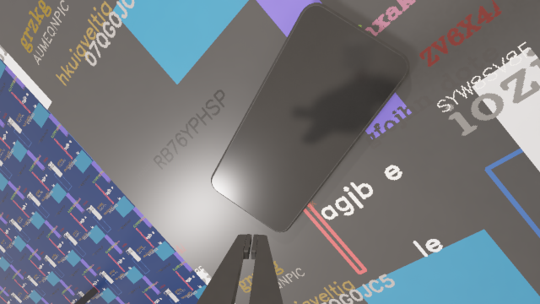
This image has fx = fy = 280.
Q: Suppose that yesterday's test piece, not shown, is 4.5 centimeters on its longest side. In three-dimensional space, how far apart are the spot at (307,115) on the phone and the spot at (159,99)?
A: 12.2 centimeters
